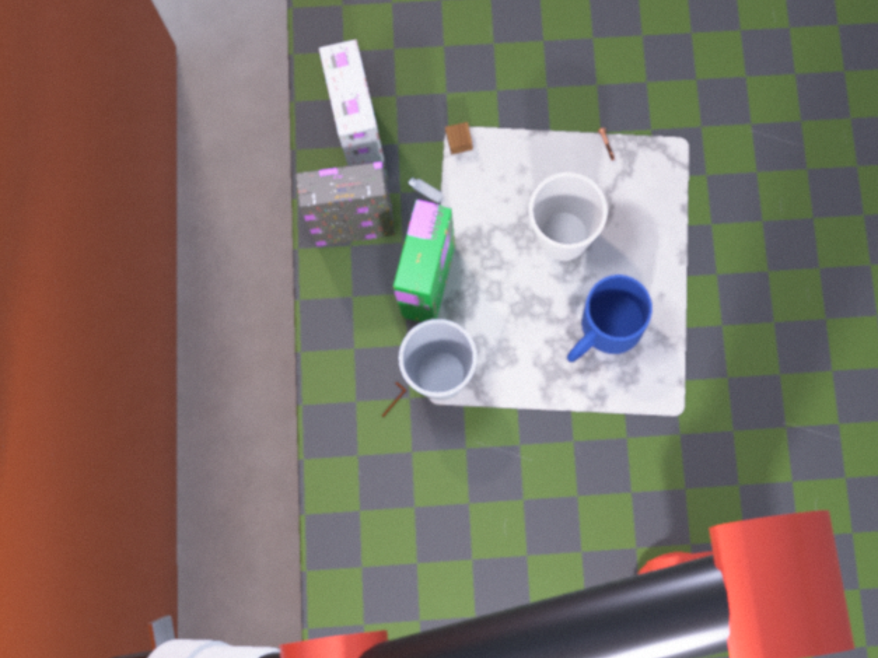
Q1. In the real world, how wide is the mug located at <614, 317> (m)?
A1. 0.07 m

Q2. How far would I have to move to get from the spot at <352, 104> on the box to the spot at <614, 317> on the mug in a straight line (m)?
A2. 0.37 m

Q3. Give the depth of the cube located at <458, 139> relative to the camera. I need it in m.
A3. 1.71 m

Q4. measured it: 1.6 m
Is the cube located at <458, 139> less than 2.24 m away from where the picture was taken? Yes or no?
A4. yes

